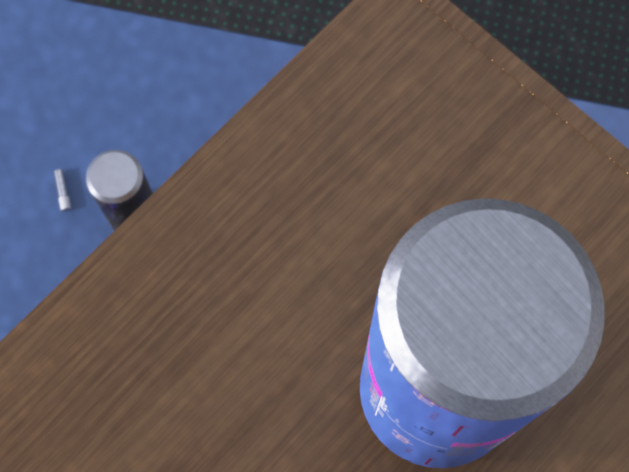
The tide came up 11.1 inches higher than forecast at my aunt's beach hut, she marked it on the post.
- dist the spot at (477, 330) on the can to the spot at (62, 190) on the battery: 39 inches
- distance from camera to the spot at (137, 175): 42.6 inches
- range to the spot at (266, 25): 90.7 inches
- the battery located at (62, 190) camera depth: 47.6 inches
